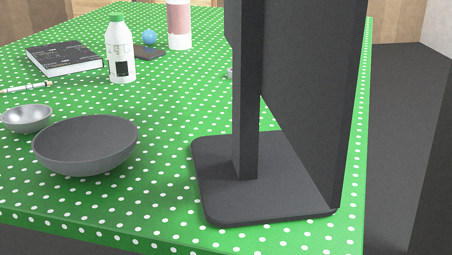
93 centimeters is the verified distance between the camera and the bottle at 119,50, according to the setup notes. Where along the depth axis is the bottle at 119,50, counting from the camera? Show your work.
Depth ≈ 93.0 cm, as given
So the depth is 93.0 cm.
